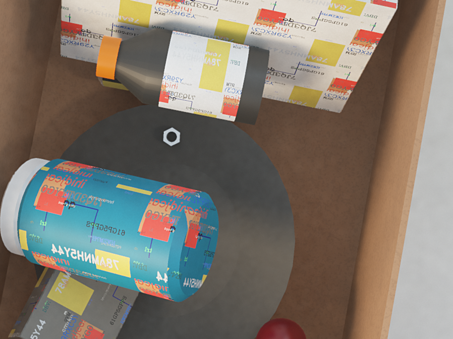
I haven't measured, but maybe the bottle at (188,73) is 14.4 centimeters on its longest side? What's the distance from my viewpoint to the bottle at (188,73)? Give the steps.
Real span ≈ 11.9 cm
Edges: (98, 55), (263, 88)
Span in the image = √((263 - 98)² + (88 - 55)²) = 168 px
Focal length ≈ 1090 px
Distance = focal length × real span / span in the image = 1090 × 11.9 / 168 = 77.2 cm
